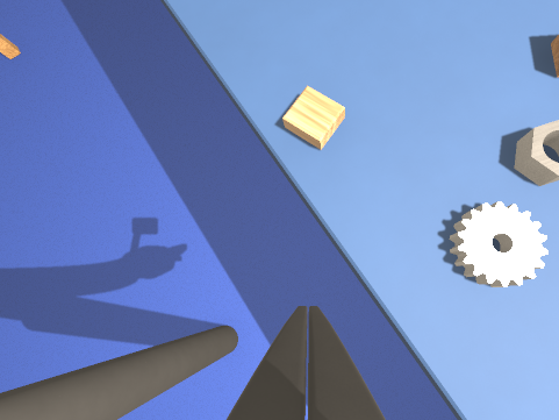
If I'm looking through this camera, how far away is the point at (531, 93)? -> About 18.7 centimeters.
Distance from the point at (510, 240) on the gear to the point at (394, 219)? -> About 6.5 centimeters.
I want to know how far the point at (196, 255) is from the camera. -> About 104.1 centimeters.
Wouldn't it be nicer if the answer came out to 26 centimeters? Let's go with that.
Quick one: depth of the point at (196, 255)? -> About 104.1 centimeters.
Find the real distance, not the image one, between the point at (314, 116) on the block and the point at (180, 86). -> About 118.9 centimeters.
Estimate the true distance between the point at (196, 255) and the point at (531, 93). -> About 99.1 centimeters.
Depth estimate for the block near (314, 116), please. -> About 19.5 centimeters.
